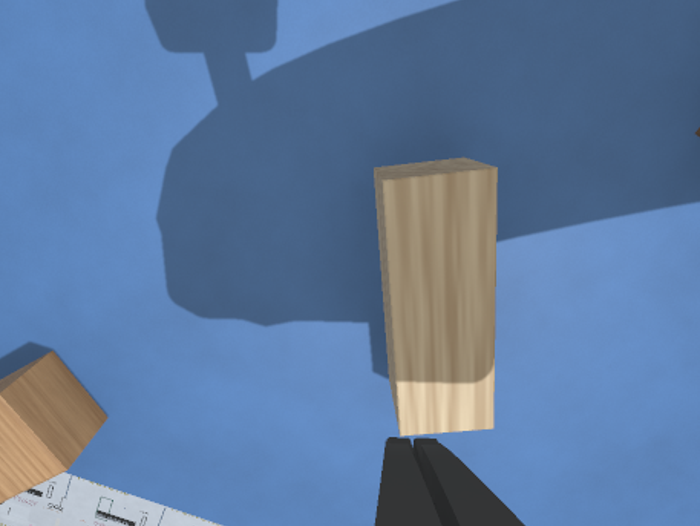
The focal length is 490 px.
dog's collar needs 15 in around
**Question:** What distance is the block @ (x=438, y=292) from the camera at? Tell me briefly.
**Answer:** Maybe 7.2 in.

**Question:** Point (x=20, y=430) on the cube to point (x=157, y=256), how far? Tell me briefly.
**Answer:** Straight line: 3.7 in.

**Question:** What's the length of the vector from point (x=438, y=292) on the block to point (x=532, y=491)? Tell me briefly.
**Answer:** About 6.3 in.

